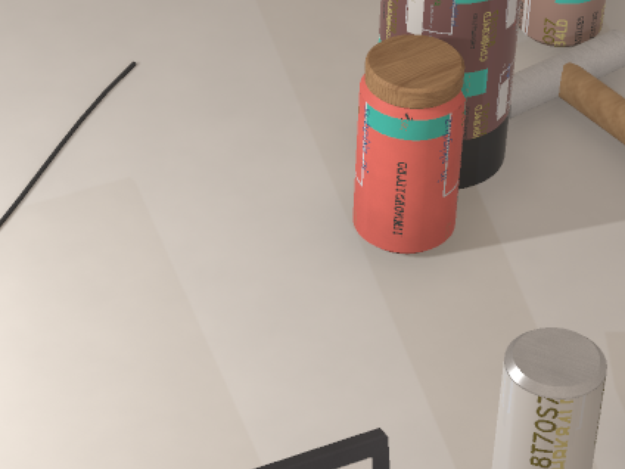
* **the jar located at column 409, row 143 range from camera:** 1.41 m
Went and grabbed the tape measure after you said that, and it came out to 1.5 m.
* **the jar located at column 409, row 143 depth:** 1.5 m
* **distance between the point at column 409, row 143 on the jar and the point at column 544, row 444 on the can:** 0.28 m
